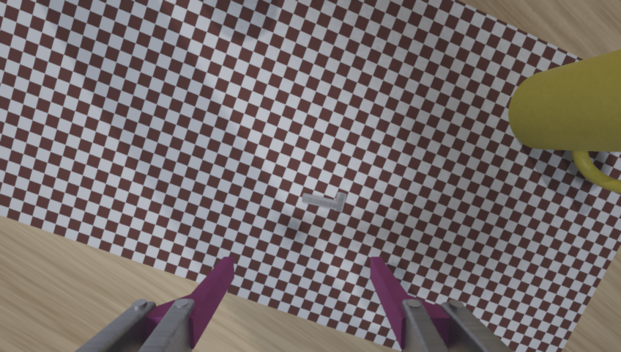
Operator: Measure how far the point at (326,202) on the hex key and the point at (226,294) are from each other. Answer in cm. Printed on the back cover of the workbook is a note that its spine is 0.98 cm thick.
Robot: Approximately 12.9 cm.
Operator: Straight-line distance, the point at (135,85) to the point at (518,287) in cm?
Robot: About 39.7 cm, straight-line.
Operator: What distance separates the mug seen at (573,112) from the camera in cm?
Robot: Maybe 18 cm.
